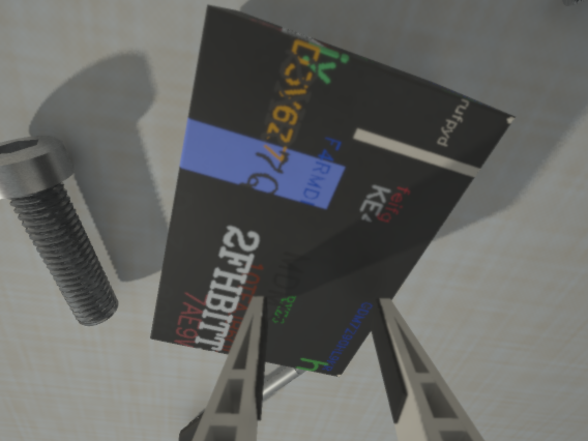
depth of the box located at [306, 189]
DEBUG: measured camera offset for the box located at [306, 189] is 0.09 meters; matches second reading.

0.09 meters

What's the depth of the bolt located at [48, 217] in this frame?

approx. 0.127 meters

